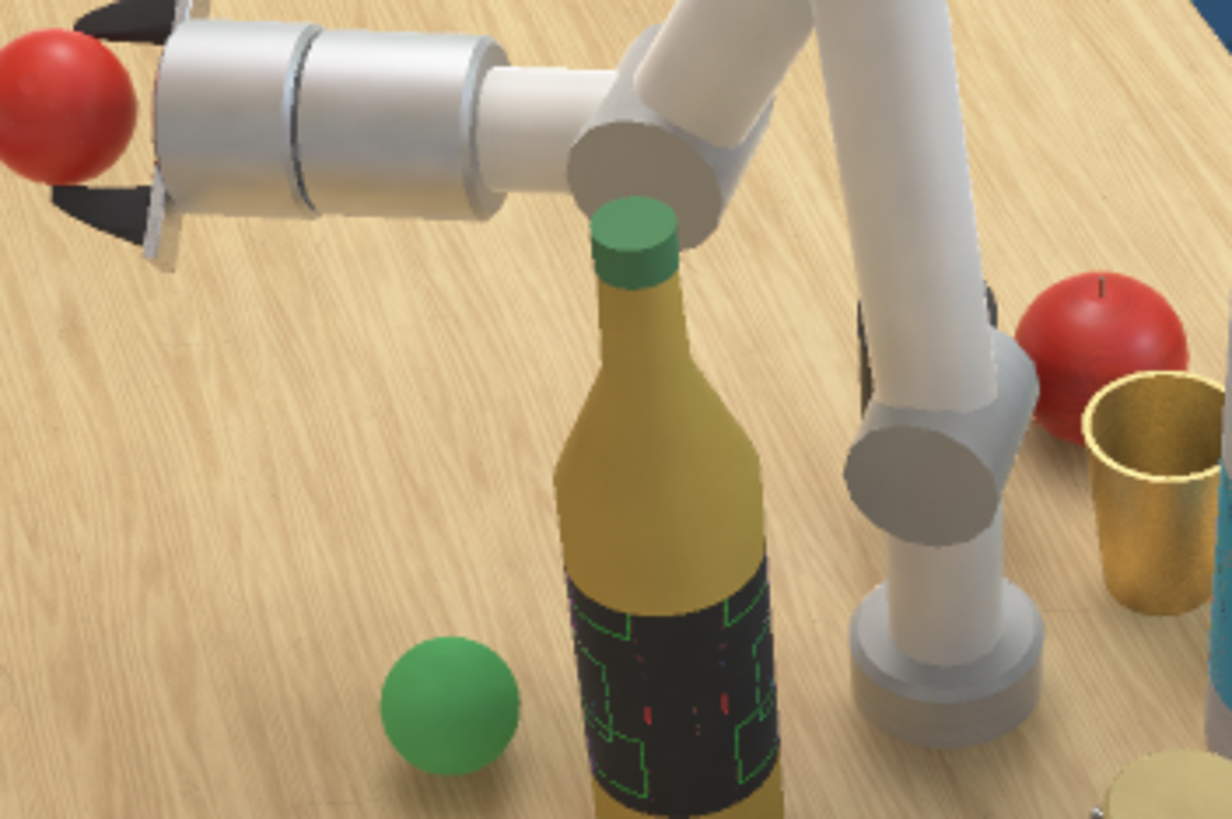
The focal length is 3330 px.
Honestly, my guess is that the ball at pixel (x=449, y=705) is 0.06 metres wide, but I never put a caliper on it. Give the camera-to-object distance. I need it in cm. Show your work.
Physical size ≈ 5.4 cm
Edge pixels: (401, 755), (498, 658)
Size in the image = √((498 − 401)² + (755 − 658)²) = 137 px
Distance = focal length × physical size ÷ size in the image = 3330 × 5.4 ÷ 137 = 131.3 cm
